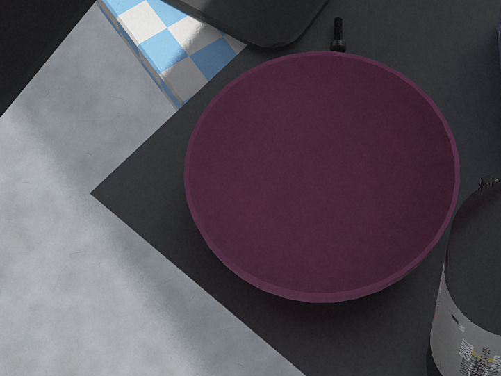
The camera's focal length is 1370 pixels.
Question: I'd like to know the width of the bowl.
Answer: 0.171 metres.

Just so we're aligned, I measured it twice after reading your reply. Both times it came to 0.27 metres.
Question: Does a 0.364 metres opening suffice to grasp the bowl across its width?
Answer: Yes.

